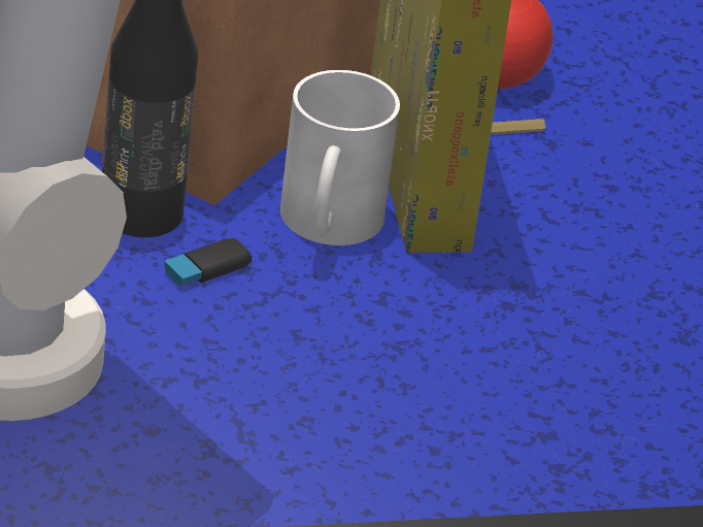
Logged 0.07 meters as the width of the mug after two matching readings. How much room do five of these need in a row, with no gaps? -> That would be 0.35 meters.
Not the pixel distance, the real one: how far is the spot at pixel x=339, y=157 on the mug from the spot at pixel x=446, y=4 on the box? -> I get 0.13 meters.
